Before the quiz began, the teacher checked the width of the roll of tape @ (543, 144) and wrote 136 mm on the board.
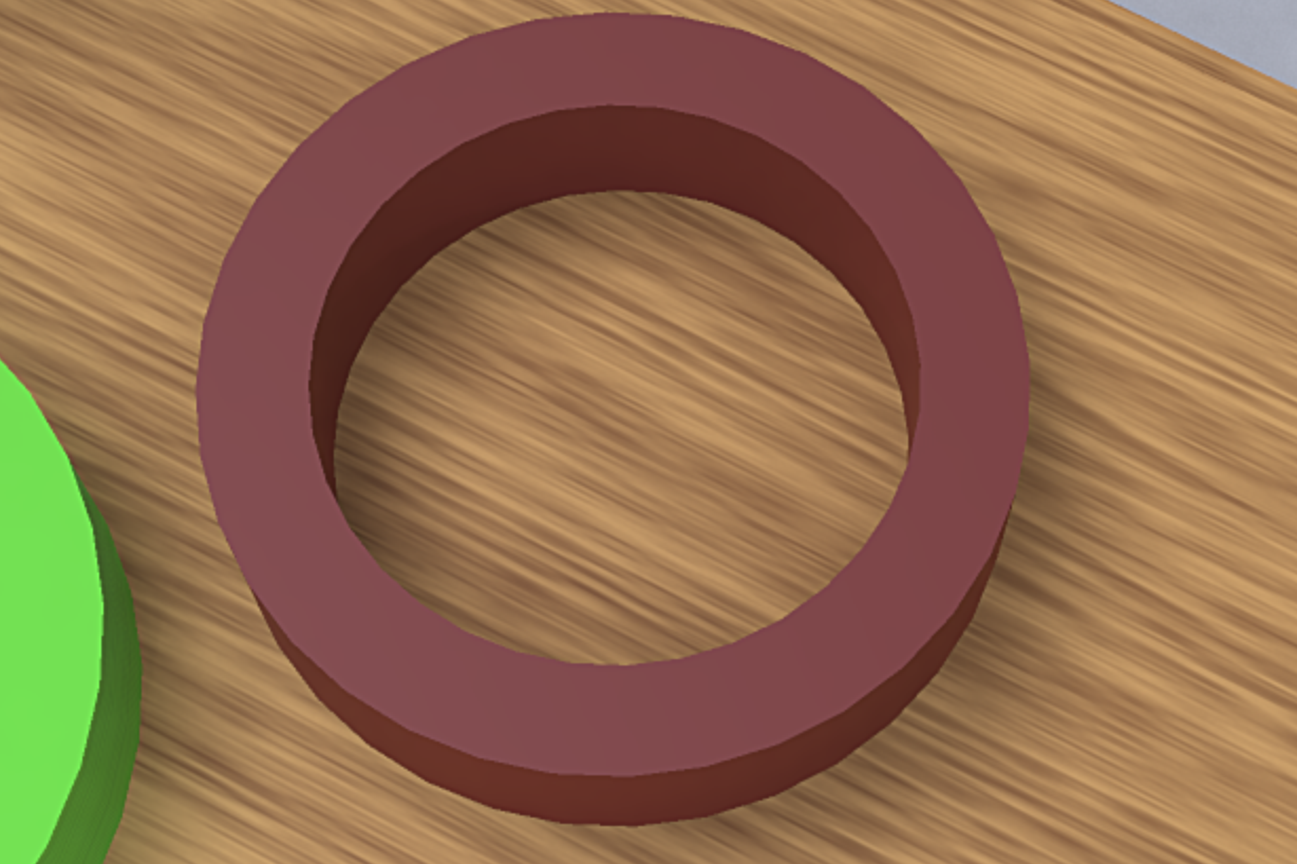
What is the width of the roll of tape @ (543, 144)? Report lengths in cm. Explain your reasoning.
True size = 13.6 cm (from the question)
So the width is 13.6 cm.
